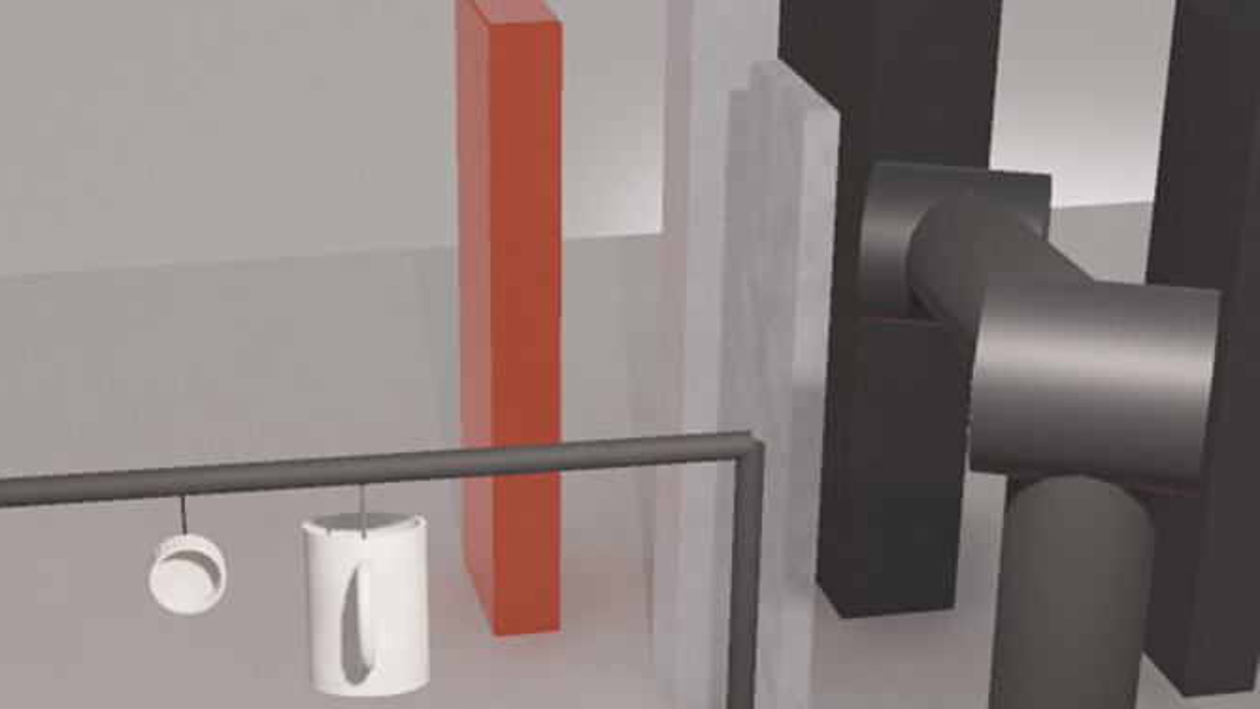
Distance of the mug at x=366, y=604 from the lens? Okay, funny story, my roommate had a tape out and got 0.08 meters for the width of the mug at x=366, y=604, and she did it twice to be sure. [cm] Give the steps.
Physical span ≈ 8.0 cm, as given
Opposite edges: (307, 604), (427, 601)
Apparent span = √((427 − 307)² + (604 − 601)²) = 120 px
Focal length ≈ 2540 px
Distance from the camera = focal length × physical span ÷ apparent span = 2540 × 8.0 ÷ 120 = 169.3 cm
